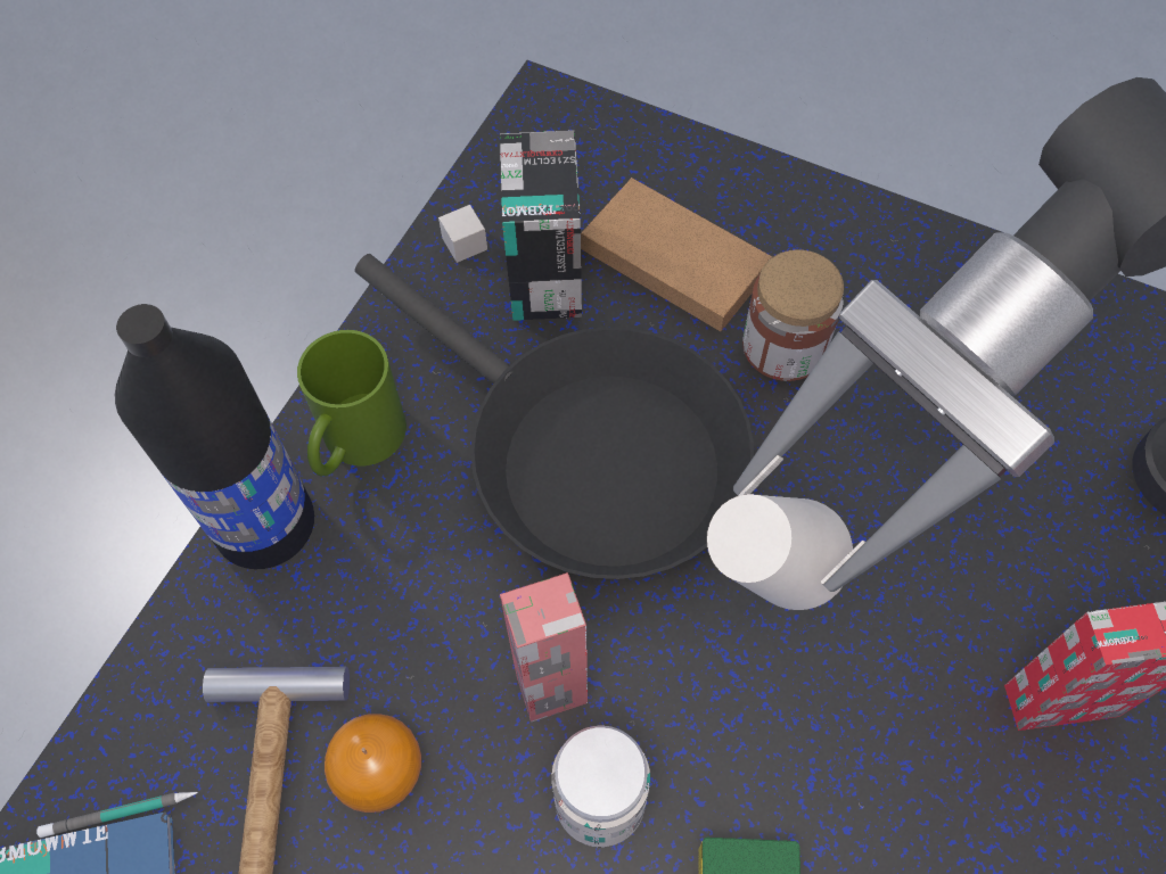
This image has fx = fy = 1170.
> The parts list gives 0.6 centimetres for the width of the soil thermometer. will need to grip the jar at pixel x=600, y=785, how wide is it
6.6 centimetres
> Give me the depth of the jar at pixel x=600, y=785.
79.9 centimetres
